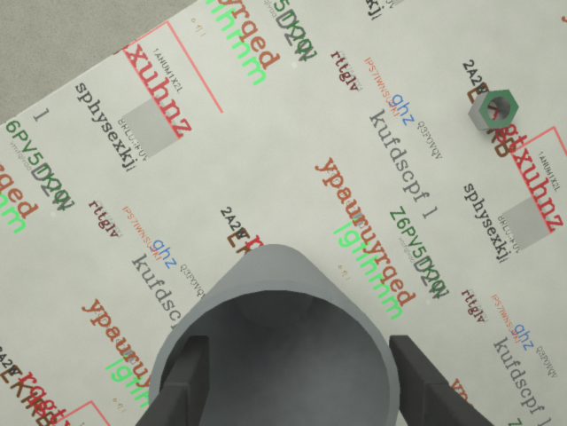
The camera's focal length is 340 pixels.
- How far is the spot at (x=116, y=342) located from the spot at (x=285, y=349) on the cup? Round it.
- 10 centimeters
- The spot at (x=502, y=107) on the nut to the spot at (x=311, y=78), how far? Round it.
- 11 centimeters
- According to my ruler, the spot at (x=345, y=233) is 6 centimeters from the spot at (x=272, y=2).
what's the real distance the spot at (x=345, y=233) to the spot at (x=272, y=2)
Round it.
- 6 centimeters
